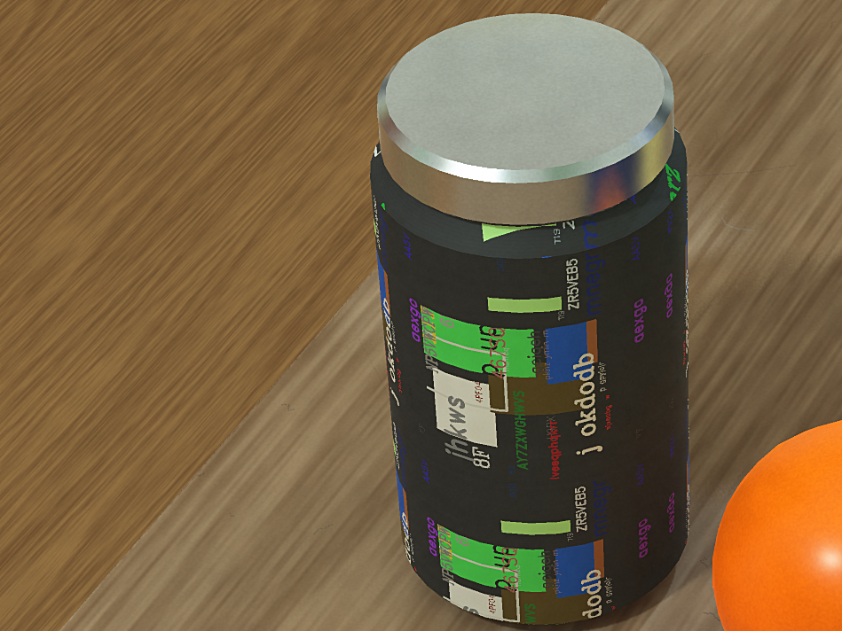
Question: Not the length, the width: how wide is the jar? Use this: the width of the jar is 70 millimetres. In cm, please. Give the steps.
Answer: Physical size ≈ 7.0 cm (as stated)
So the width is 7.0 cm.
